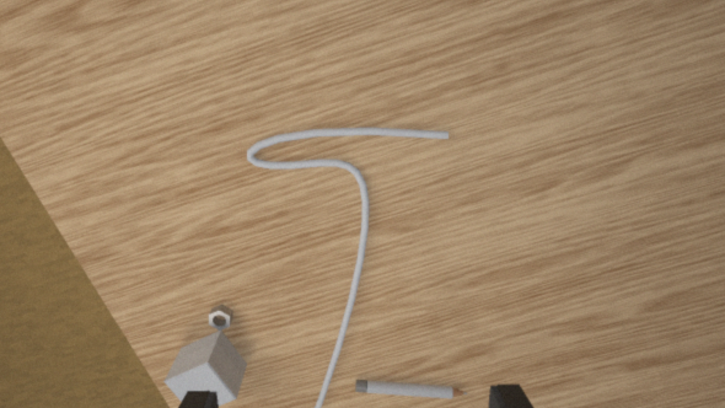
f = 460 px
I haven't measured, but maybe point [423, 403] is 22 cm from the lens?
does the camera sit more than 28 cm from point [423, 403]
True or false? true
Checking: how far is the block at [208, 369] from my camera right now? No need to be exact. It's roughly 40 cm from the lens.
